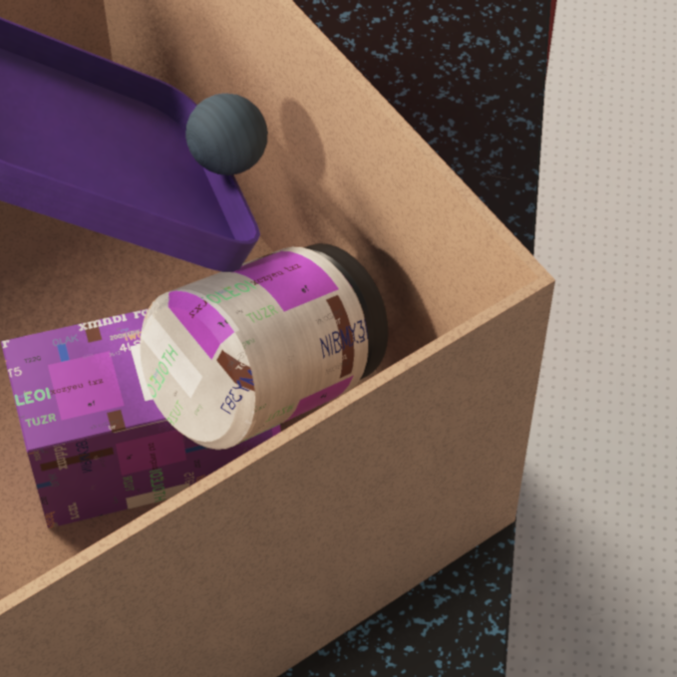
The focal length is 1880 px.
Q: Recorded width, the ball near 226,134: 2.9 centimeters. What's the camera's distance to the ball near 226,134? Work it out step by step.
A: True size = 2.9 cm (given)
Edge pixels: (186, 134), (267, 134)
Size in pixels = 267 - 186 = 81 px
Distance = focal length * true size / size in pixels = 1880 * 2.9 / 81 = 67.3 cm
